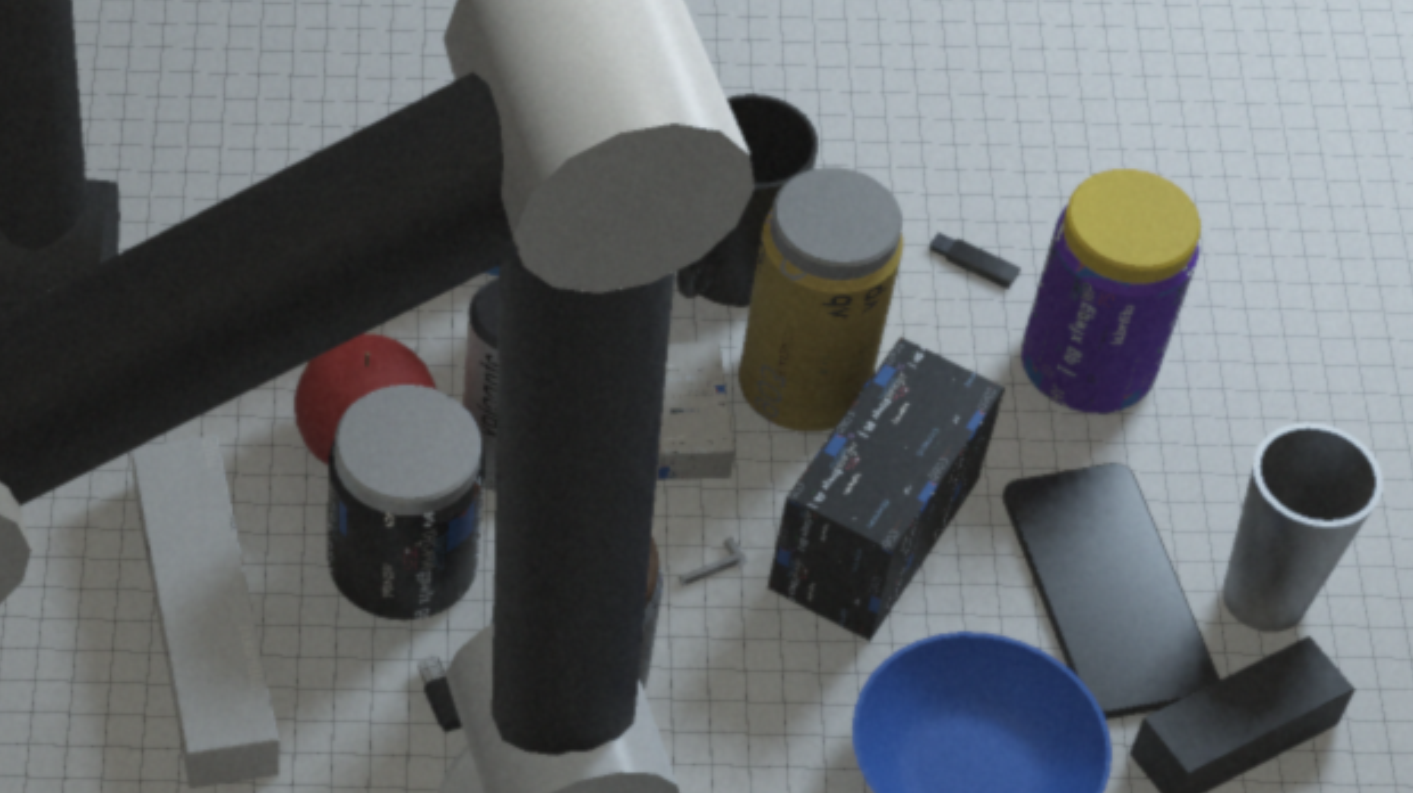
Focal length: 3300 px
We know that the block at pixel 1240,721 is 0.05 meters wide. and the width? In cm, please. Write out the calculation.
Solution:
True size ≈ 5.0 cm (given)
No estimate is needed, so the answer is 5.0 cm.
